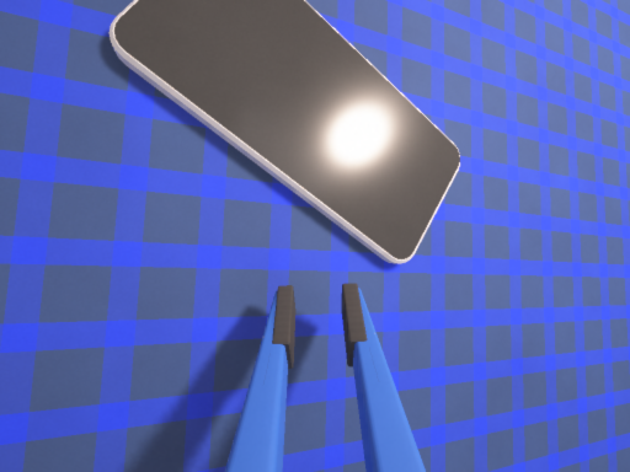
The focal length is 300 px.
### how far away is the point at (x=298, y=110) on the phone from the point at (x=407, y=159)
61 mm

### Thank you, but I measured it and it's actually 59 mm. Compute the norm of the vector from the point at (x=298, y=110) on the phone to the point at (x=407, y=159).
59 mm

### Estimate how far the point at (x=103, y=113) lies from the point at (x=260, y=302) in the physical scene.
94 mm

